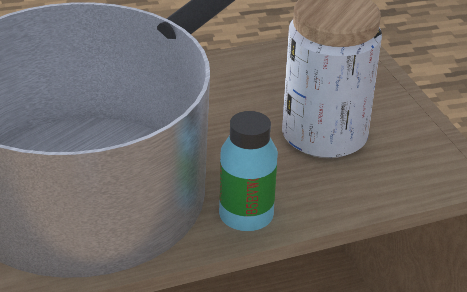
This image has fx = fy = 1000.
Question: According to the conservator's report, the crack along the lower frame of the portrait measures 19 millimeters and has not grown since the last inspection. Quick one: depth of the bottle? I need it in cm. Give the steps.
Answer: Physical size ≈ 4.2 cm
Edges: (220, 169), (276, 172)
Size in the image = √((276 - 220)² + (172 - 169)²) = 56 px
Depth = focal length × physical size / size in the image = 1000 × 4.2 / 56 = 75.0 cm
